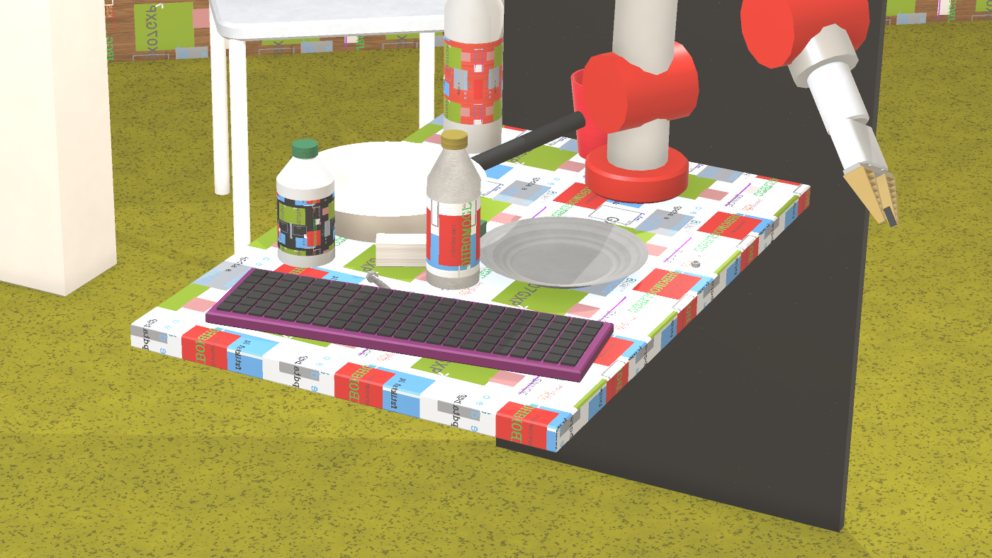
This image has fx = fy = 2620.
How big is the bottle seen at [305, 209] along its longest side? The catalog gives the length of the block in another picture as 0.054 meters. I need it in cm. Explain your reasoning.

Distance from the camera ≈ 303.6 cm
Endpoints: (305, 139), (305, 267)
Apparent size = 267 − 139 = 128 px
True size = distance from the camera × apparent size / focal length = 303.6 × 128 / 2620 = 14.8 cm
